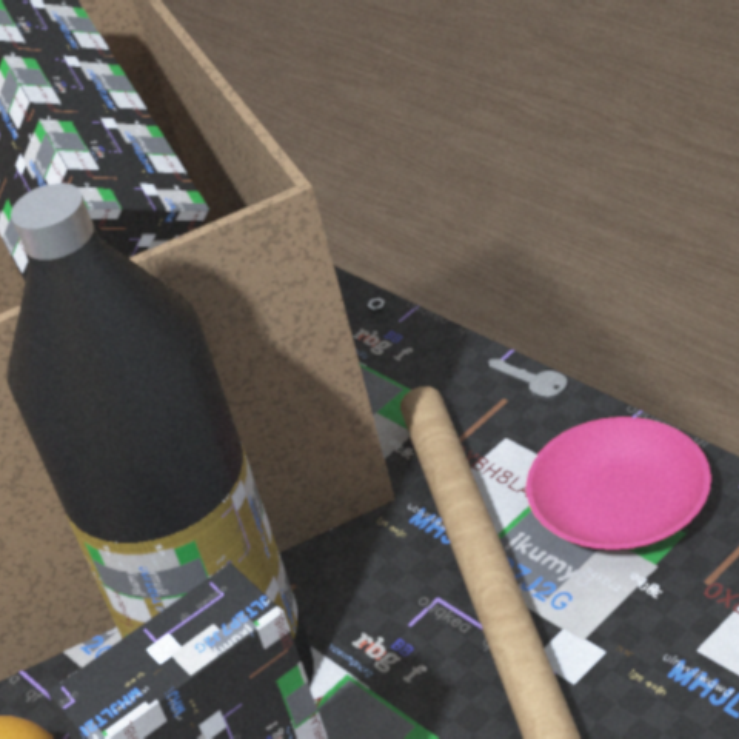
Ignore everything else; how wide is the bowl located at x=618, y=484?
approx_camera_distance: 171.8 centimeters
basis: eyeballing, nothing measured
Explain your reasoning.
Depth: about 87.9 cm
Opposite edges: (527, 483), (708, 483)
Apparent span = 708 - 527 = 181 px
Focal length: about 1650 px
Actual span = depth * apparent span / focal length = 87.9 * 181 / 1650 = 9.6 cm
